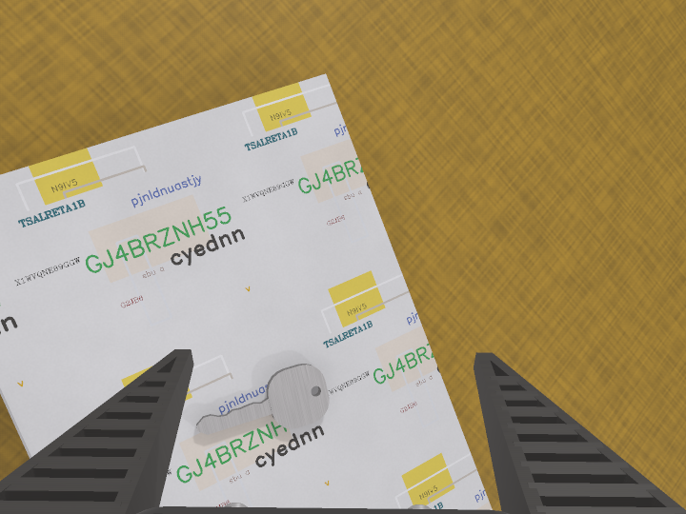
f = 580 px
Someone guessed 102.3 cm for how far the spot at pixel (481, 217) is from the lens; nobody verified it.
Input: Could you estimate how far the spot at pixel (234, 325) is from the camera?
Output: 21.9 cm.
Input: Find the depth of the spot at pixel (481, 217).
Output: 27.8 cm.
